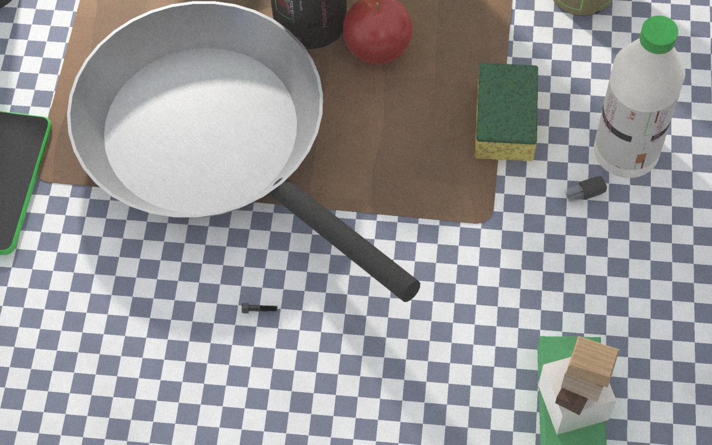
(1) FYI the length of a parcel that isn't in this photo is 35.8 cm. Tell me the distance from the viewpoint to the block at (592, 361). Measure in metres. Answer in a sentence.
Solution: Relative to the camera, the block at (592, 361) sits at a depth of 1.077 m.
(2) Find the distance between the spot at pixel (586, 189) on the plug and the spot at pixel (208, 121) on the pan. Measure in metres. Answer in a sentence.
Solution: The vector from the spot at pixel (586, 189) on the plug to the spot at pixel (208, 121) on the pan has a length of 0.365 m.
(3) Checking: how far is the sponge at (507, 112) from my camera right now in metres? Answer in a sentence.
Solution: Measured from the camera, the sponge at (507, 112) is 1.307 m away.
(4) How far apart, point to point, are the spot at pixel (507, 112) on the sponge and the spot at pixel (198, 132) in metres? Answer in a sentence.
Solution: As the crow flies, the spot at pixel (507, 112) on the sponge to the spot at pixel (198, 132) is 0.295 m.
